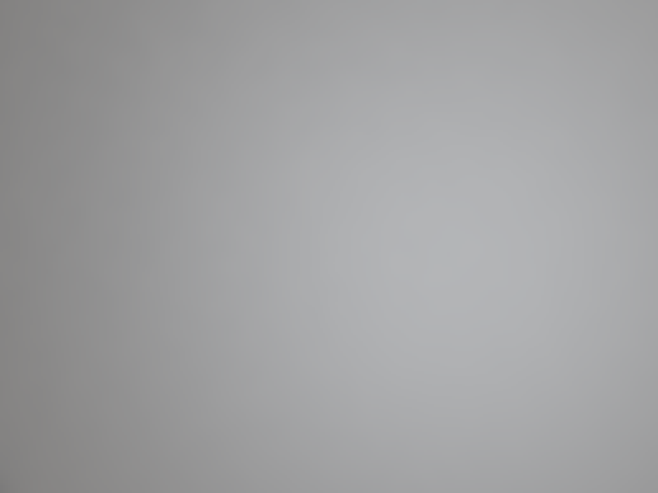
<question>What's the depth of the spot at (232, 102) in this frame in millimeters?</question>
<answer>209 mm</answer>
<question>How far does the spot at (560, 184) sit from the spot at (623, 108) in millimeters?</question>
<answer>16 mm</answer>
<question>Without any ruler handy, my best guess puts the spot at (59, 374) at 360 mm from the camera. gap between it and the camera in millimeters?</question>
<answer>218 mm</answer>
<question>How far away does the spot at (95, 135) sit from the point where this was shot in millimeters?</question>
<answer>211 mm</answer>
